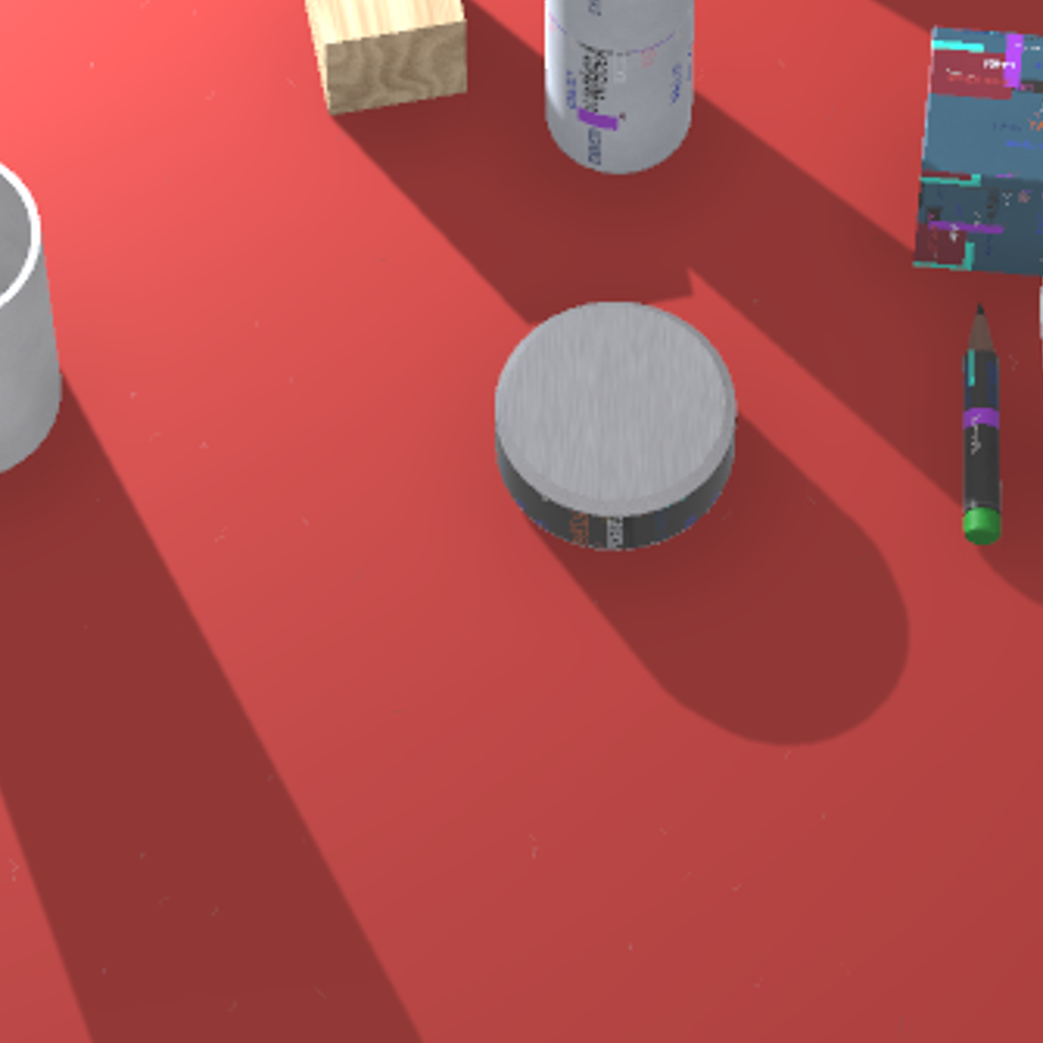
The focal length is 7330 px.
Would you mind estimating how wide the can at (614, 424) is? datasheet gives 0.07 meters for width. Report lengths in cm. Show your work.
Physical size ~ 7.0 cm (given)
Answer: 7.0 cm
